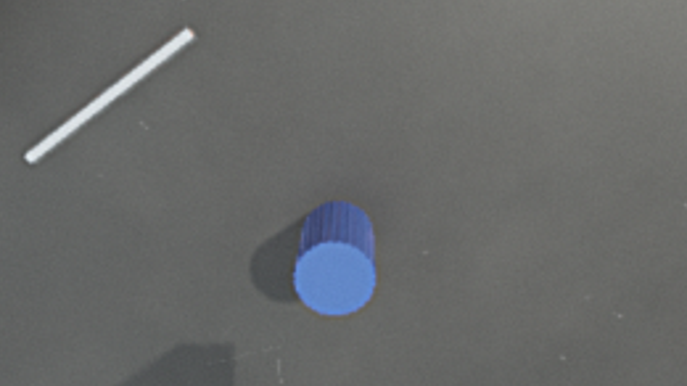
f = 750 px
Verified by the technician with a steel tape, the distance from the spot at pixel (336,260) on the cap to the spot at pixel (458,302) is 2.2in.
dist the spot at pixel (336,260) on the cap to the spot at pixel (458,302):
2.2in
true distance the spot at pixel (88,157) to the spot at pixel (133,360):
2.8in
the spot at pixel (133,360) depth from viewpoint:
9.6in
